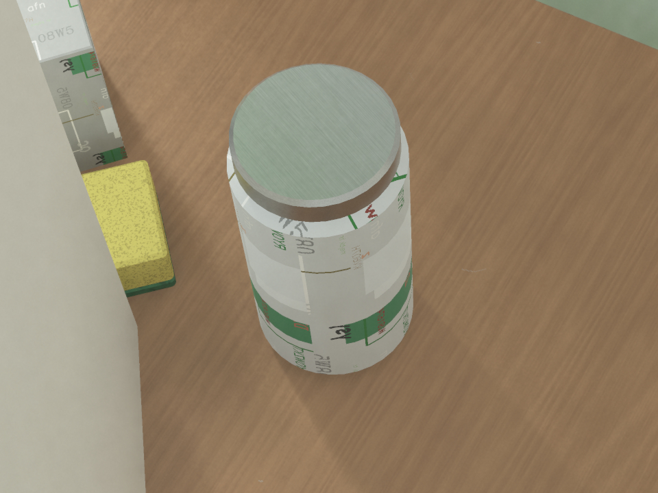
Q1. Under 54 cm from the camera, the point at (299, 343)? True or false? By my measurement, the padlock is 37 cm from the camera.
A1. false

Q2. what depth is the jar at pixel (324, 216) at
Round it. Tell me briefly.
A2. Depth: 59 cm.

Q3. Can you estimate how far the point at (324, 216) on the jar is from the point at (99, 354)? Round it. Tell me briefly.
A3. Around 10 cm, point to point.

